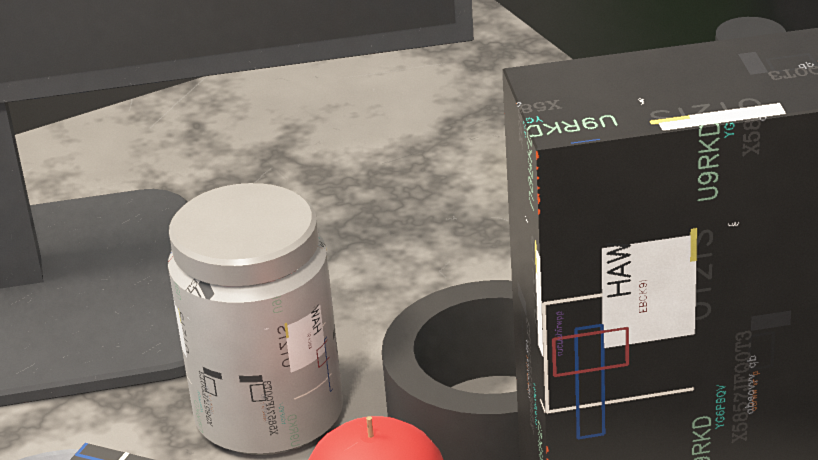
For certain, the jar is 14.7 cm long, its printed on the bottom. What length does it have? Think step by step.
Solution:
True size = 14.7 cm (given)
Answer: 14.7 cm
